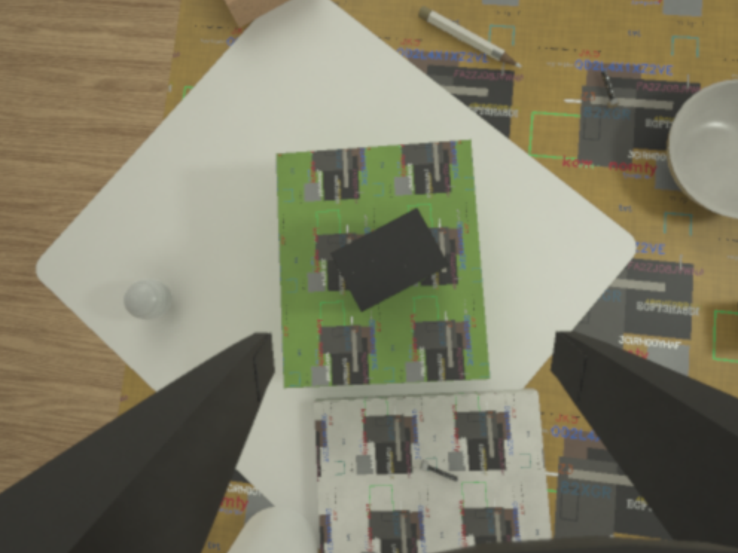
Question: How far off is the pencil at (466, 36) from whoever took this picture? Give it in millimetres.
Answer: The camera is 357 millimeters from the pencil at (466, 36).

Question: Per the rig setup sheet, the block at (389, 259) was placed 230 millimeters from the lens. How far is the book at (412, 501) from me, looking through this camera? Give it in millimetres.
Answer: That's 326 millimeters.

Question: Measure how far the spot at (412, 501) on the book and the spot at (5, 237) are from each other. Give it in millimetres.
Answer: It comes to 1805 millimeters.

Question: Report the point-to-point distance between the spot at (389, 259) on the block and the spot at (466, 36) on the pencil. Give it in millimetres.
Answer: It comes to 277 millimeters.

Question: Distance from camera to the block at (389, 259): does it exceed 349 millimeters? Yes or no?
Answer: No.

